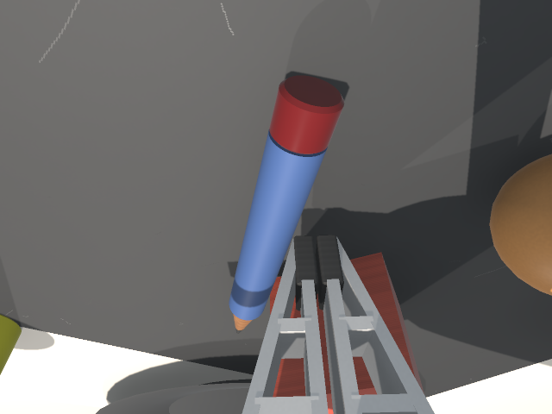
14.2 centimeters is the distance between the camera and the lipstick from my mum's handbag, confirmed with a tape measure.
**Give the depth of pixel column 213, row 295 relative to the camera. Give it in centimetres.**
15.6

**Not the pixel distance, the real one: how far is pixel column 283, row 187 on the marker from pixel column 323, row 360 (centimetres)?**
6.4

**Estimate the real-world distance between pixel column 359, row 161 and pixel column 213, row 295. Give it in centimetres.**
9.2

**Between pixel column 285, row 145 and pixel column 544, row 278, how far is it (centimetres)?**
7.2

